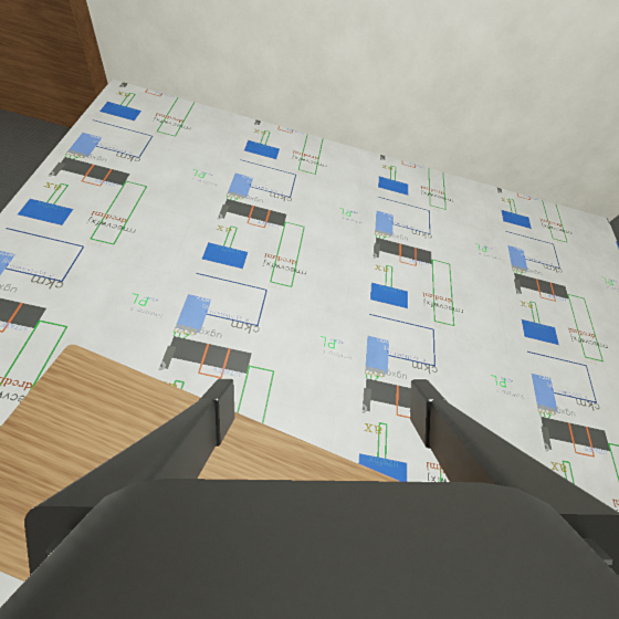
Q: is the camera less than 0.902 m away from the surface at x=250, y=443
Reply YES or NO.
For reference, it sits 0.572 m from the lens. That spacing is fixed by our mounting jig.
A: YES
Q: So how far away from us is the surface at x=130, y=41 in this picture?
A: approximately 0.86 m
